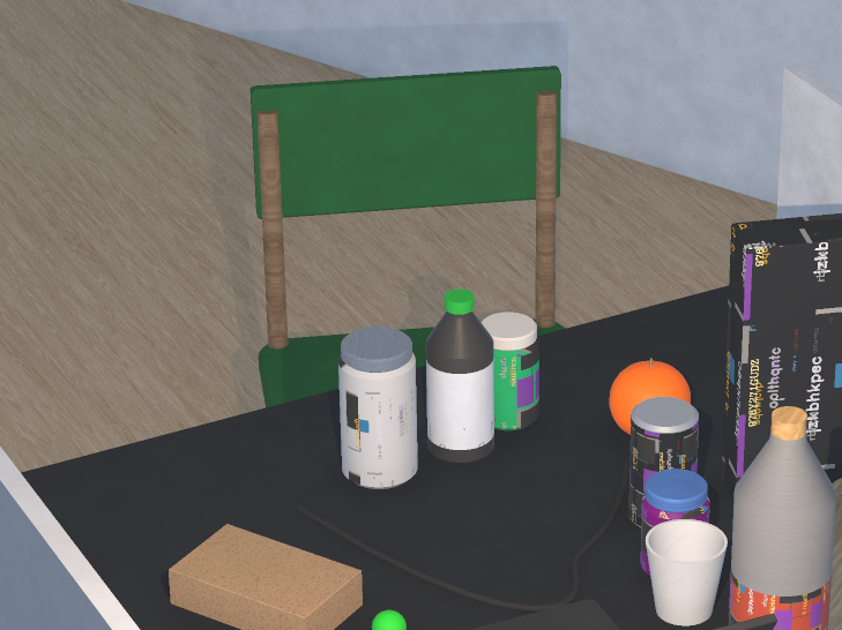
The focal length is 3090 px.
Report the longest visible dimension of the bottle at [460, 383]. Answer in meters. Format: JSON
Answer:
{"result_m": 0.18}
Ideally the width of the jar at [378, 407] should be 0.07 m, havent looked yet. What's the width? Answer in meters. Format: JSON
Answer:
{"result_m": 0.08}
